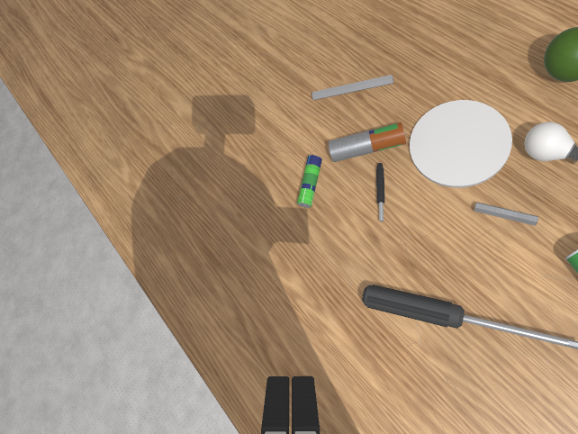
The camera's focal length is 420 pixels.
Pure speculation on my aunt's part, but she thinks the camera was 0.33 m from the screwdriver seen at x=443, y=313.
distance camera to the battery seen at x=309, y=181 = 0.398 m
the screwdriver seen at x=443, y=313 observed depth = 0.318 m
